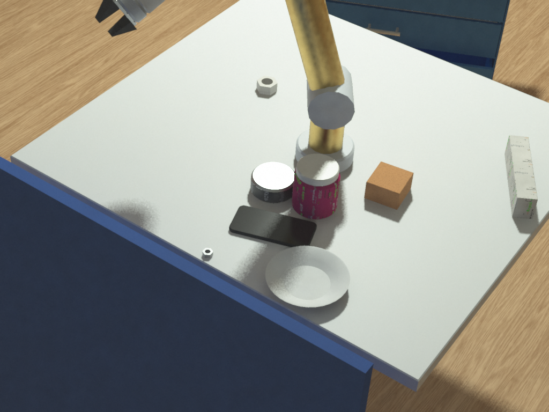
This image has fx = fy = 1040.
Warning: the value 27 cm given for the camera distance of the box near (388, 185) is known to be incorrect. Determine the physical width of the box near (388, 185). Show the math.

Distance: about 192.2 cm
Edges: (369, 178), (408, 192)
Apparent span = sqrt((408 - 369)^2 + (192 - 178)^2) = 41 px
Actual span = distance * apparent span / focal length = 192.2 * 41 / 1040 = 7.6 cm
